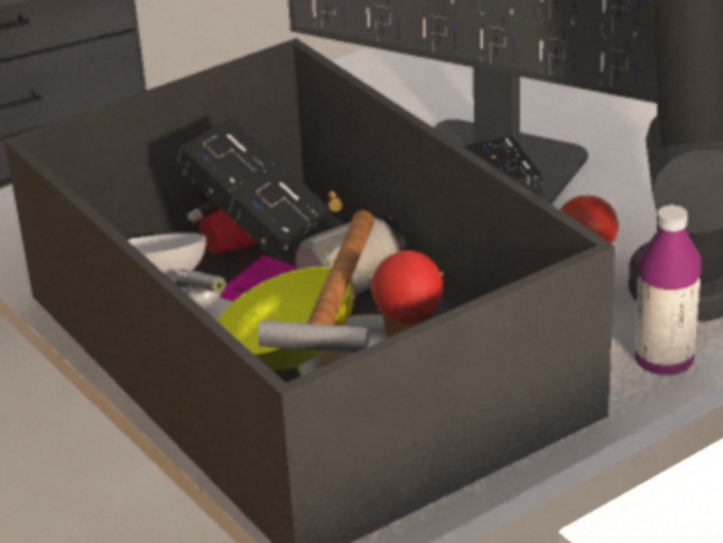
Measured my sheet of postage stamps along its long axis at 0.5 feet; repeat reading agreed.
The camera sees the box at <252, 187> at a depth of 7.1 feet.
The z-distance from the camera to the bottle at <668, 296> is 6.6 feet.
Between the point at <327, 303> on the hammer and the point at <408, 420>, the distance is 0.6 feet.
